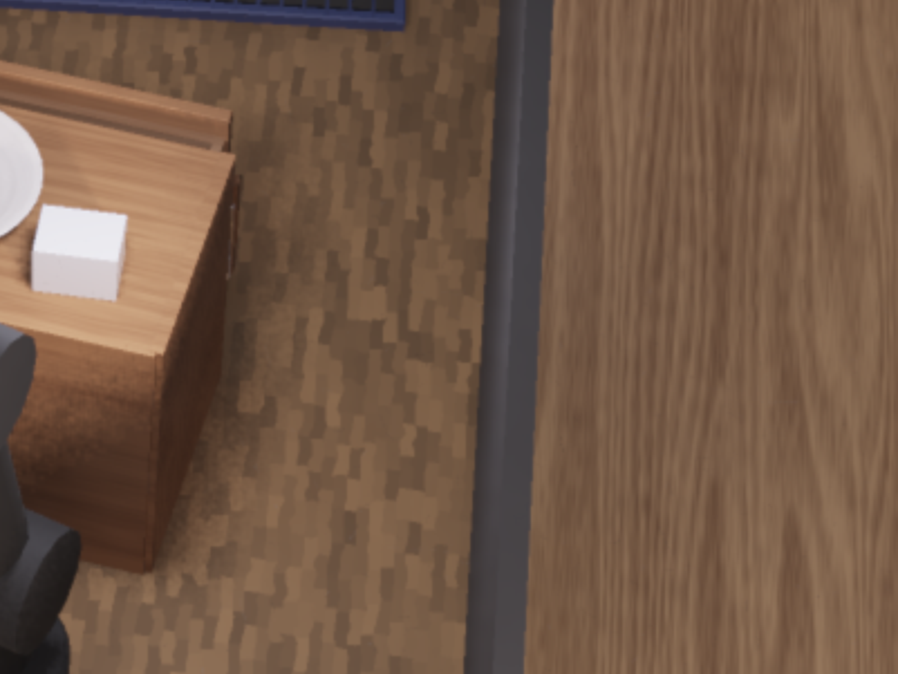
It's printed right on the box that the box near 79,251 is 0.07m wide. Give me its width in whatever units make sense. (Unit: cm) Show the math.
True size = 7.0 cm (given)
There's nothing to calculate: the width is 7.0 cm.
